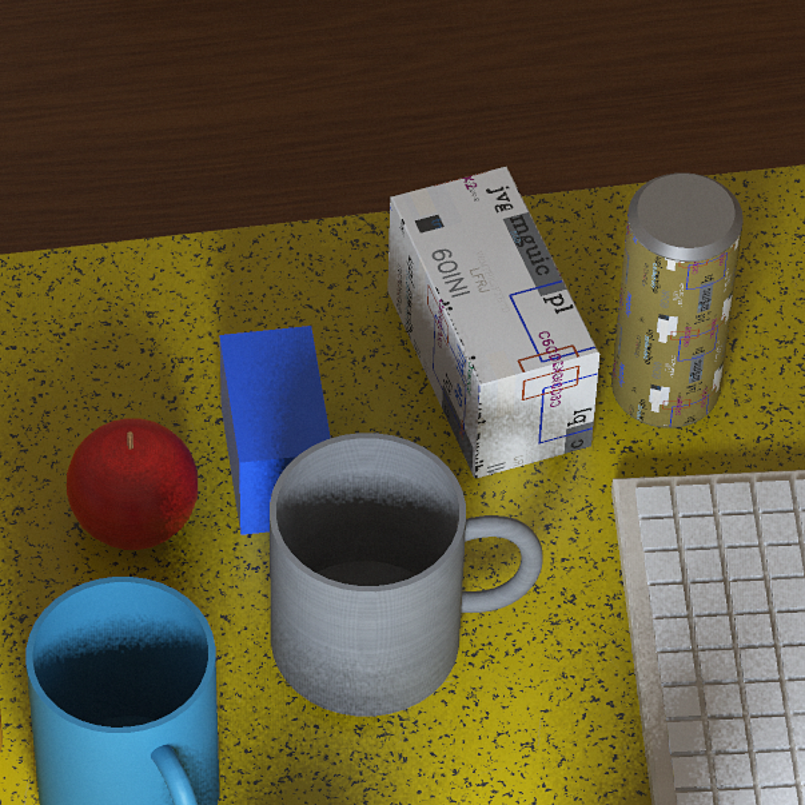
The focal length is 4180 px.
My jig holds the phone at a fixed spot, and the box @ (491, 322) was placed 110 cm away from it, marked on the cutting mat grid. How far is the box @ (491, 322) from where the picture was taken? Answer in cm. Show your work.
Depth = 110.0 cm (from the question)
No estimate is needed, so the answer is 110.0 cm.
